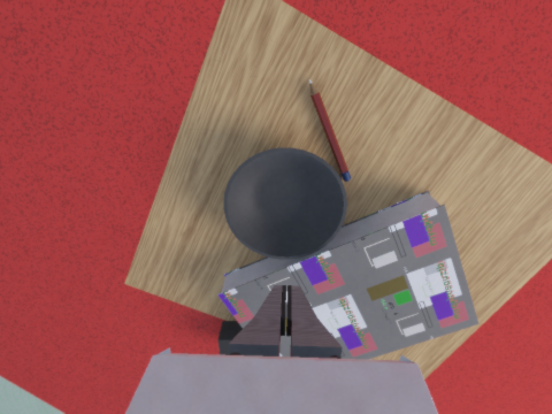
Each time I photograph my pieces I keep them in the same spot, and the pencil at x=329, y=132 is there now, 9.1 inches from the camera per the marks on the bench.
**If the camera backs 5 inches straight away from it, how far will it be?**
14.1 inches

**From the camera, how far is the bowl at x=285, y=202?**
10.2 inches

